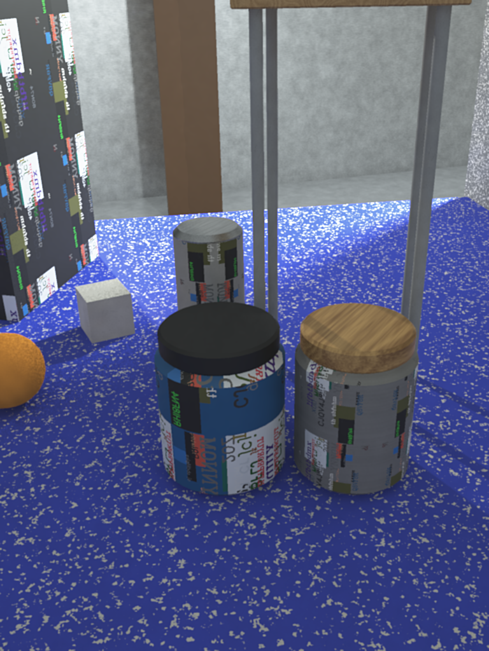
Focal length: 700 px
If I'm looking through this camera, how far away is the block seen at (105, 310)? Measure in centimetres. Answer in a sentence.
The range from the camera to the block seen at (105, 310) is 63.8 cm.
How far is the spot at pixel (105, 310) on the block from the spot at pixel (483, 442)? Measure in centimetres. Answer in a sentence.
The direct distance between the spot at pixel (105, 310) on the block and the spot at pixel (483, 442) works out to 34.2 cm.
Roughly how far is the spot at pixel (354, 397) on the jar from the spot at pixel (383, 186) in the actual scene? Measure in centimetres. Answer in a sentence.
The distance from the spot at pixel (354, 397) on the jar to the spot at pixel (383, 186) is 356.2 cm.
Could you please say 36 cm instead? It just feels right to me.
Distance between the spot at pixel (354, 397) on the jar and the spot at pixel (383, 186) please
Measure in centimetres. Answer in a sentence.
Going straight from the spot at pixel (354, 397) on the jar to the spot at pixel (383, 186) covers 356.2 cm.
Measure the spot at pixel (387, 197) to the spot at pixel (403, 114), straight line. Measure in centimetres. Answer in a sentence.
The segment joining the spot at pixel (387, 197) and the spot at pixel (403, 114) has a length of 62.7 cm.
